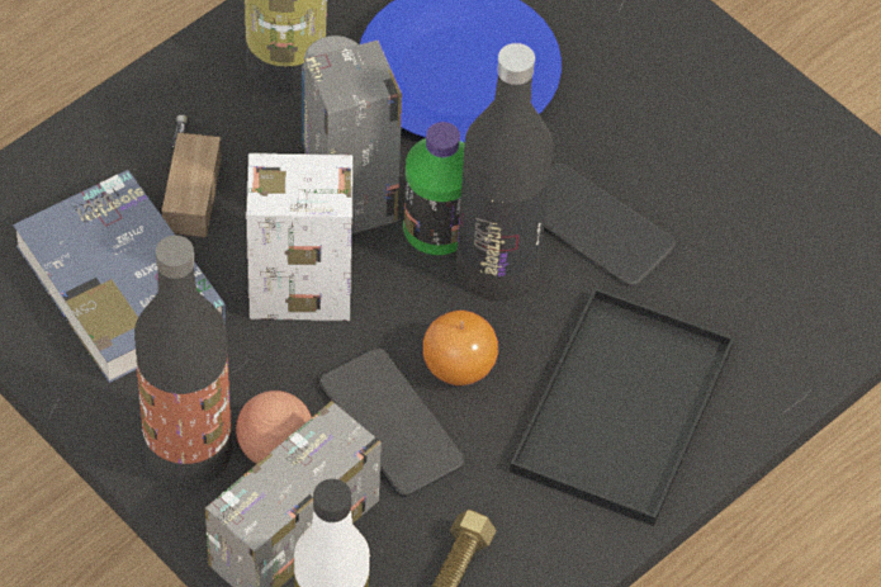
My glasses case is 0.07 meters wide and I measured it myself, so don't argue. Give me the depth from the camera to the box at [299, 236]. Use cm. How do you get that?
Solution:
True size ≈ 8.9 cm
Edge pixels: (248, 236), (351, 237)
Size in pixels = √((351 - 248)² + (237 - 236)²) = 103 px
Focal length ≈ 2890 px
Distance from the camera = focal length · true size / size in pixels = 2890 · 8.9 / 103 = 249.7 cm
